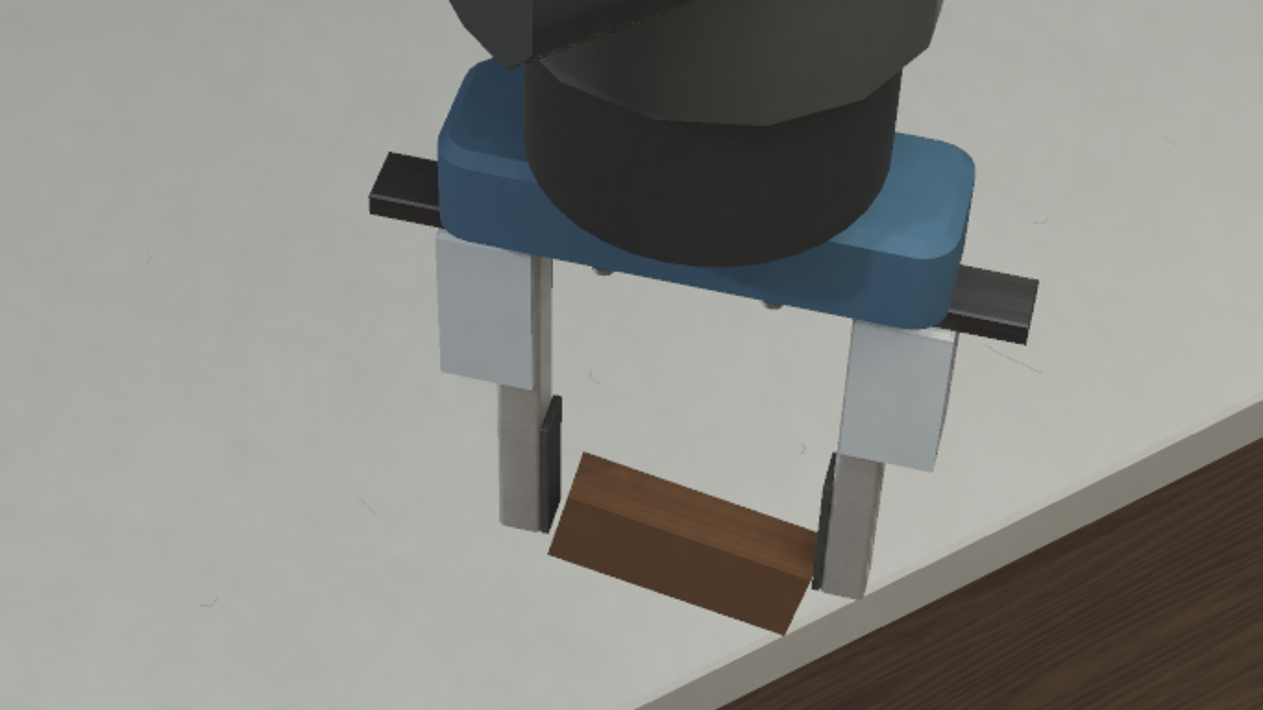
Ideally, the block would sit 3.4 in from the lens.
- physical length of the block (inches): 2.2
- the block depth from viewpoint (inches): 24.2
